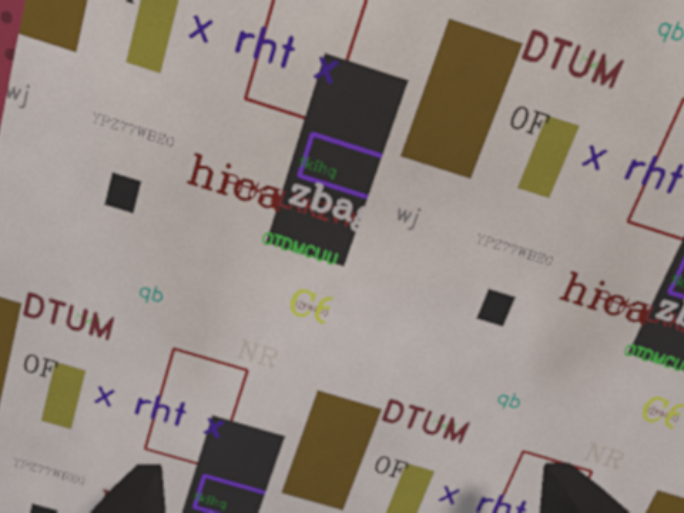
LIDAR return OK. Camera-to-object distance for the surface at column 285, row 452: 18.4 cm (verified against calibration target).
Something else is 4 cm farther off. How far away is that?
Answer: 22.4 cm
